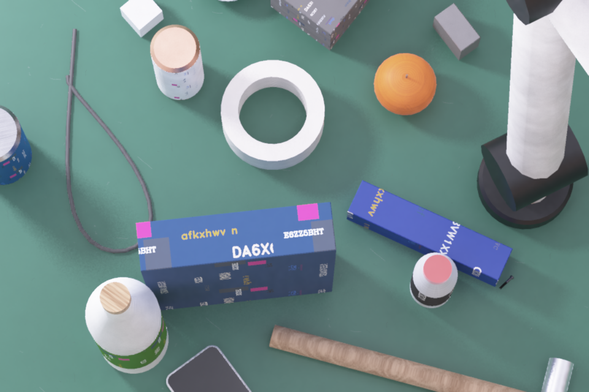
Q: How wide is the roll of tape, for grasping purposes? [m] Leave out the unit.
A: 0.11
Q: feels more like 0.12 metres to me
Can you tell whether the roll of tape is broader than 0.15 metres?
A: No
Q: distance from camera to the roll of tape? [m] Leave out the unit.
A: 2.75
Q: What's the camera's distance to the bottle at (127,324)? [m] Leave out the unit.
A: 2.5
